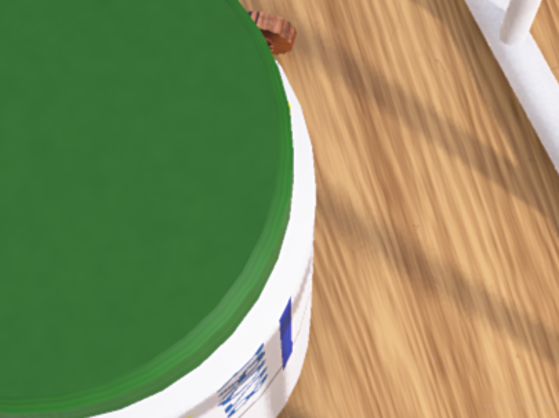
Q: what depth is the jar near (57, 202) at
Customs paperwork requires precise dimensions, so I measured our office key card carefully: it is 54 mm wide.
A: 178 mm
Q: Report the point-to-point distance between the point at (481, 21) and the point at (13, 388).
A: 170 mm
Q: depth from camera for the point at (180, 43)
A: 184 mm
